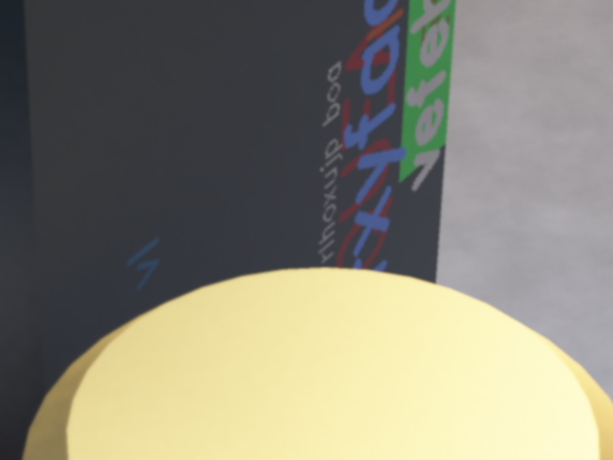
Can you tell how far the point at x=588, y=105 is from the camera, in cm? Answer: 198.8 centimeters
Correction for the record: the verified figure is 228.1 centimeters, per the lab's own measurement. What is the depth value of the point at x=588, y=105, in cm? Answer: 228.1 centimeters
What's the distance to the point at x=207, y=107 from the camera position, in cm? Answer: 28.6 centimeters
